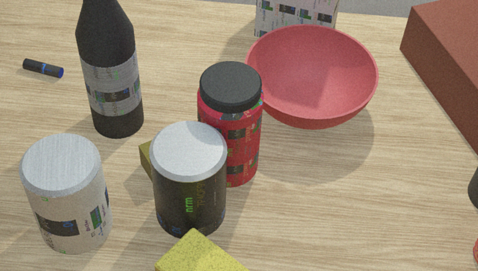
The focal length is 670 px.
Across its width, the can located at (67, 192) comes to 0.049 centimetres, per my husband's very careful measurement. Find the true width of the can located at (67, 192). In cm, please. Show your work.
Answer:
0.049 centimetres can't be right, so I'll go by the picture.
Distance ≈ 62.4 cm
Endpoints: (30, 206), (105, 181)
Size in the image = √((105 - 30)² + (206 - 181)²) = 79 px
Real size = distance × size in the image / focal length = 62.4 × 79 / 670 = 7.4 cm
